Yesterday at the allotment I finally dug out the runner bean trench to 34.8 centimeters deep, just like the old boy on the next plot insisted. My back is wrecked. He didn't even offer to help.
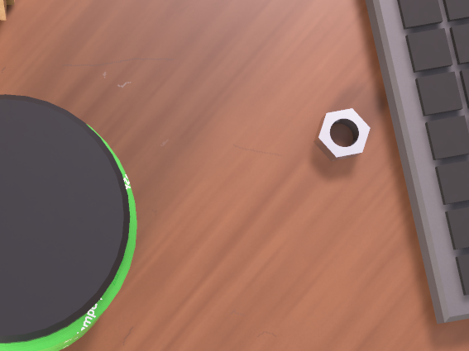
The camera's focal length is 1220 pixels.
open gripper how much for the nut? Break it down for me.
Depth ≈ 51.3 cm
Edges: (323, 151), (360, 118)
Size in pixels = √((360 - 323)² + (151 - 118)²) = 50 px
Actual size = depth × size in pixels / focal length = 51.3 × 50 / 1220 = 2.1 cm
